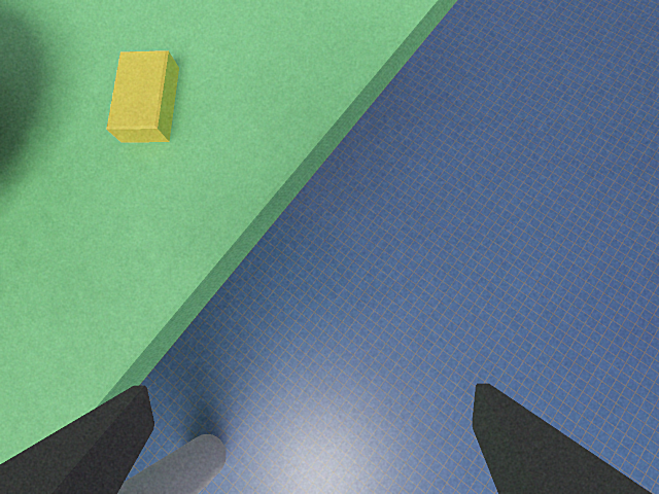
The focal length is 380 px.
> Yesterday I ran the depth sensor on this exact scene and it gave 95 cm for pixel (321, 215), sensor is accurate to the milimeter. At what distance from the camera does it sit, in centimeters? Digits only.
95
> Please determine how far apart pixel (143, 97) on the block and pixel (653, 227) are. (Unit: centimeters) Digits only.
111
